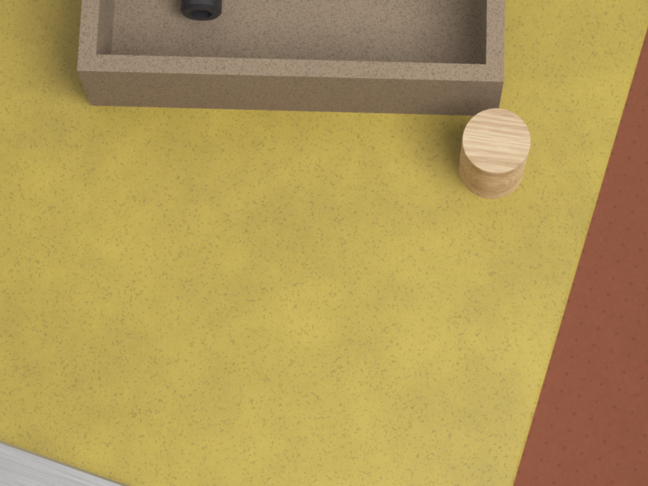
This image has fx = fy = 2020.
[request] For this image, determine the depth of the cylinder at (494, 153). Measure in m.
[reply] 1.41
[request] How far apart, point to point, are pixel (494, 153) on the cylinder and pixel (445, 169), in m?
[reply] 0.07
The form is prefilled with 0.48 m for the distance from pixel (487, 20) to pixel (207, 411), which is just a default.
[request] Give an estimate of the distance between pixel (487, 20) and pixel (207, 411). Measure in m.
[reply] 0.34
